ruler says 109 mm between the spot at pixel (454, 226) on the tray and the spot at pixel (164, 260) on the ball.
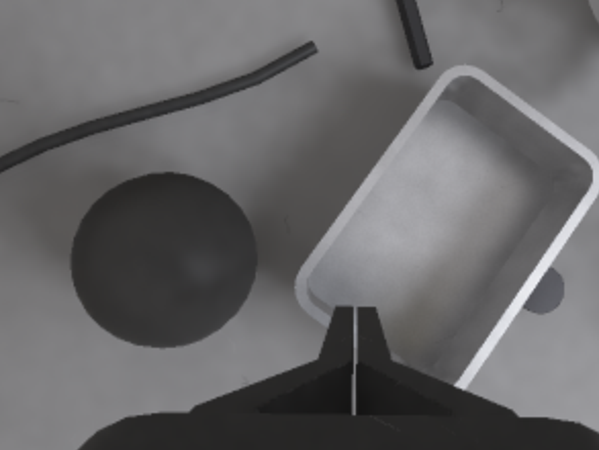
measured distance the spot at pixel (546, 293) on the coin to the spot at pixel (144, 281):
147 mm
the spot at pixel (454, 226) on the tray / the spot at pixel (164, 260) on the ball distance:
109 mm
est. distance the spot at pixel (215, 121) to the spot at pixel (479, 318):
124 mm
